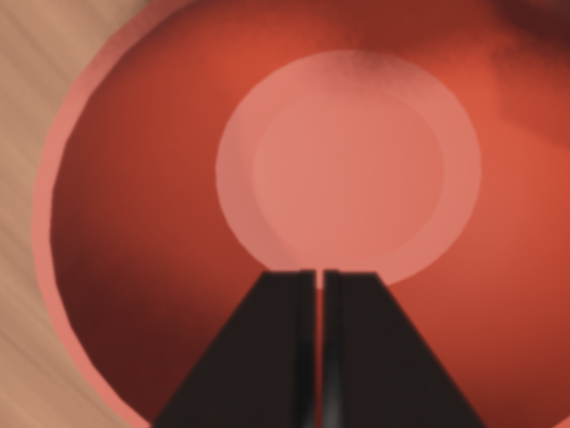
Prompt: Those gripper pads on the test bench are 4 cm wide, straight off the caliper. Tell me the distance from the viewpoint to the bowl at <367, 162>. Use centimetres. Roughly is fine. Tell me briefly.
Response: That's 15 cm.

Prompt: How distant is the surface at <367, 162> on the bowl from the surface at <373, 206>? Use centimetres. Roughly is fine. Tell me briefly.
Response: 1 cm

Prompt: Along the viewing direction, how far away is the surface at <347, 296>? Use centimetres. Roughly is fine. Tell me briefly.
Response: It's 9 cm away.

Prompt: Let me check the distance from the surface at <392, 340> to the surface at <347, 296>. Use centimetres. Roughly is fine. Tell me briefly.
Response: That's roughly 1 cm.

